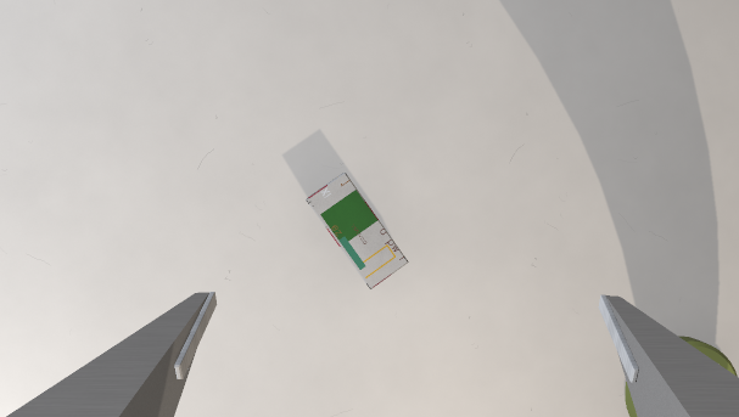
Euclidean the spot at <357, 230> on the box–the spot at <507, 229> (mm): 131
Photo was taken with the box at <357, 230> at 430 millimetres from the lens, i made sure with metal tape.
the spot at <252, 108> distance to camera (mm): 476
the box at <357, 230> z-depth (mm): 430
